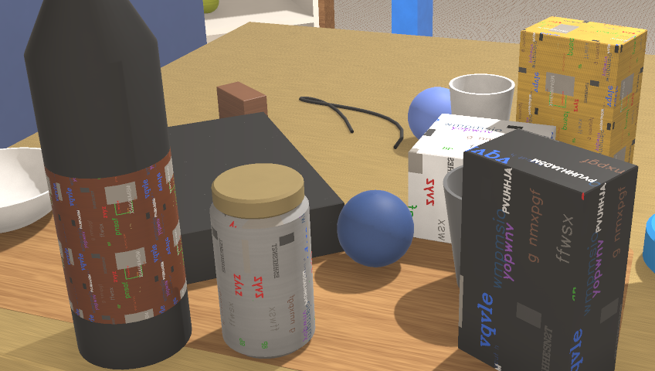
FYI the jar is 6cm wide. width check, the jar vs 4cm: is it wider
Yes.

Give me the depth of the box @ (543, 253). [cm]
50

